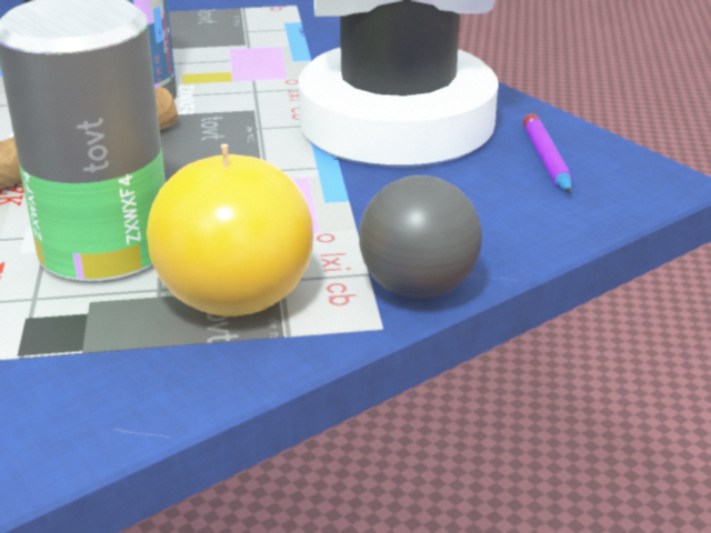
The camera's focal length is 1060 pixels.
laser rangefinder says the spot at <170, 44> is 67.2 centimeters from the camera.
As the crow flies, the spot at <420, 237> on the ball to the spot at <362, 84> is 18.1 centimeters.
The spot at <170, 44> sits 67.2 centimeters from the camera.
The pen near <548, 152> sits 60.3 centimeters from the camera.
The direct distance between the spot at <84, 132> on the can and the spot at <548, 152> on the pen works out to 26.9 centimeters.
